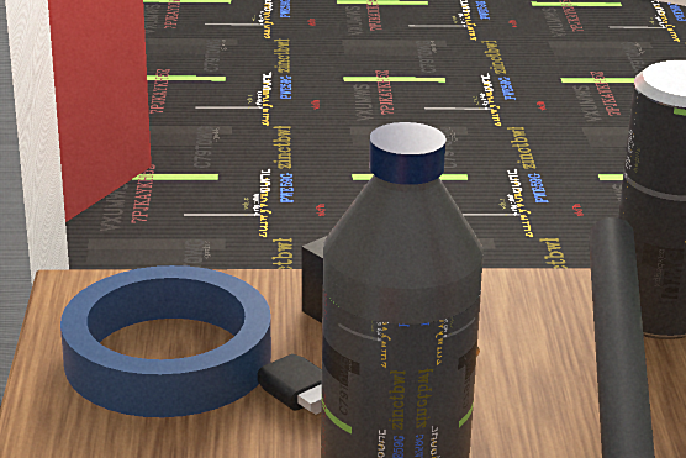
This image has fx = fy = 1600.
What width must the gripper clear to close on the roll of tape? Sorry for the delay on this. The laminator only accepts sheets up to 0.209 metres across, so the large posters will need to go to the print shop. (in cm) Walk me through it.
Distance ≈ 76.0 cm
Endpoints: (62, 341), (270, 341)
Apparent size = 270 - 62 = 208 px
Physical size = distance × apparent size / focal length = 76.0 × 208 / 1600 = 9.9 cm
